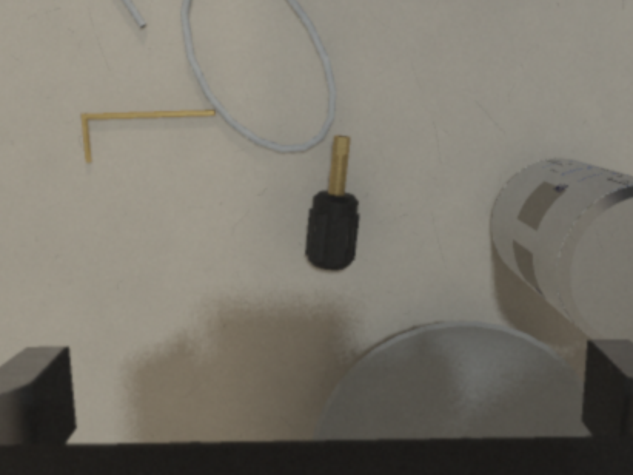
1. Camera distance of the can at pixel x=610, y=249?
Its depth is about 11.1 in.
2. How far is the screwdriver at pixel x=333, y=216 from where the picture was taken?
That's 14.2 in.
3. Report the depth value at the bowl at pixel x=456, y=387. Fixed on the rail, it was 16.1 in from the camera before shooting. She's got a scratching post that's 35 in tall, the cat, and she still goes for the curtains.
The stated value is 16.1 in.
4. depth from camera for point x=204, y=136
14.8 in from the camera.
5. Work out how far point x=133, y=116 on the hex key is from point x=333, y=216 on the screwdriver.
It comes to 4.8 in.
